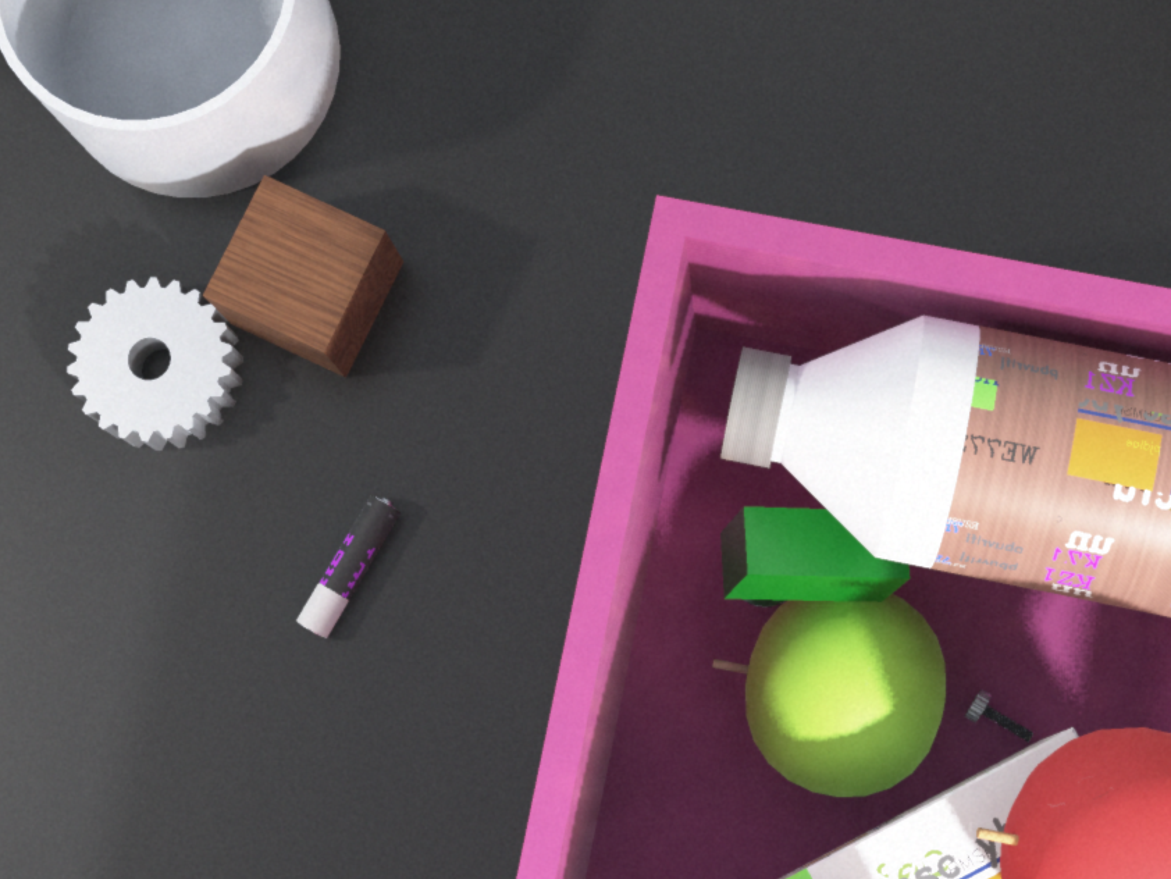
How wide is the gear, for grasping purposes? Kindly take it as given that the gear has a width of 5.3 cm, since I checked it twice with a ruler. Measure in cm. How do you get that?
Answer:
Actual span = 5.3 cm (your figure)
So the width is 5.3 cm.
